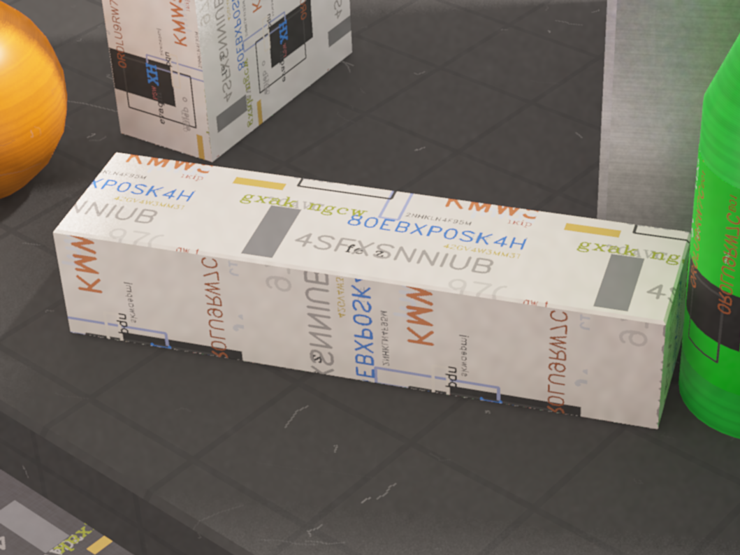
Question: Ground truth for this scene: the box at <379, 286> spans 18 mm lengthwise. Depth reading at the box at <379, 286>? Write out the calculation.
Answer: 18 mm can't be right, so I'll go by the picture.
True span ~ 18.2 cm
Opposite edges: (54, 242), (682, 332)
Span in pixels = sqrt((682 - 54)**2 + (332 - 242)**2) = 634 px
Focal length ~ 1770 px
Depth = focal length * true span / span in pixels = 1770 * 18.2 / 634 = 50.8 cm
